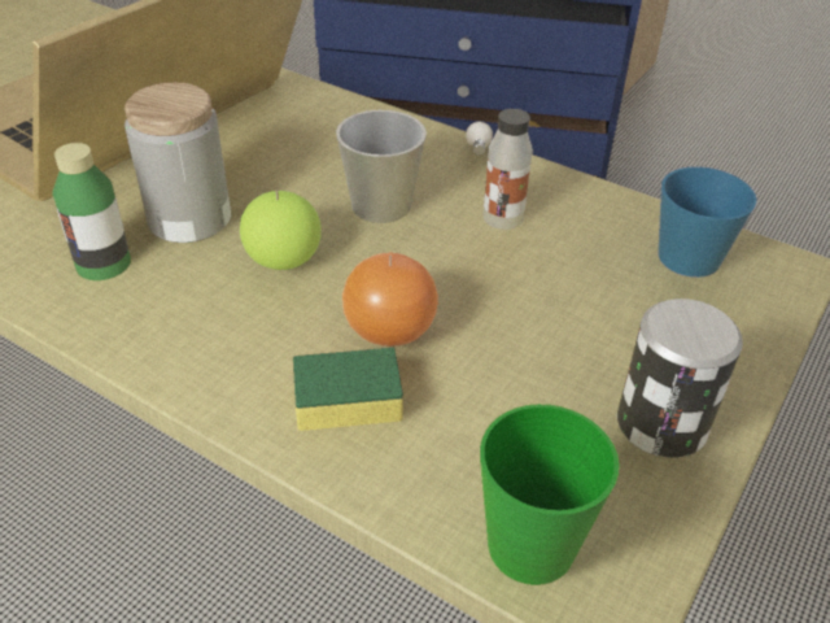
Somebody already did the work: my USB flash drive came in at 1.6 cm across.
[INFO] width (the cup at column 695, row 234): 8 cm.
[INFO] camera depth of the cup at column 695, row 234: 82 cm.
